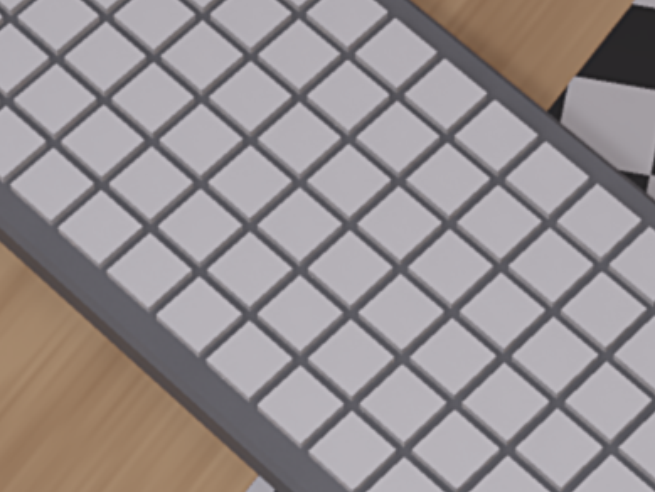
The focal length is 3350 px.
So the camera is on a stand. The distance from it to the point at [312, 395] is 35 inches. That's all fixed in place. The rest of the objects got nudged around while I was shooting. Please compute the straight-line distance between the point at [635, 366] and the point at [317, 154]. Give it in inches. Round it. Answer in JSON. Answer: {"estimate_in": 4}
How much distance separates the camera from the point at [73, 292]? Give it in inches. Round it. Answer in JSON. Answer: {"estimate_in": 36}
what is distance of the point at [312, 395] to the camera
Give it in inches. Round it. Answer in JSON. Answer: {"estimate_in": 35}
